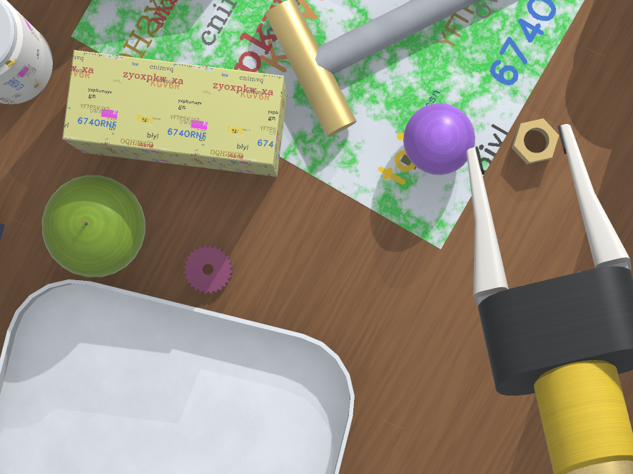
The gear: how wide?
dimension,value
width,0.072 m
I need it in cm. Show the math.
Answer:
True size ≈ 7.2 cm (as stated)
Answer: 7.2 cm
